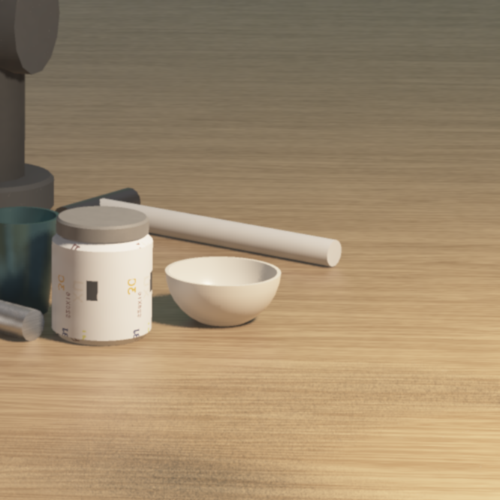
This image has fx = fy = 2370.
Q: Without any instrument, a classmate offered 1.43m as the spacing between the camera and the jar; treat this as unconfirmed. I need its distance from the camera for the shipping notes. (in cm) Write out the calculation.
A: True size ≈ 11.8 cm
Edge pixels: (102, 206), (102, 344)
Size in pixels = 344 − 206 = 138 px
Depth = focal length × true size ÷ size in pixels = 2370 × 11.8 ÷ 138 = 202.7 cm
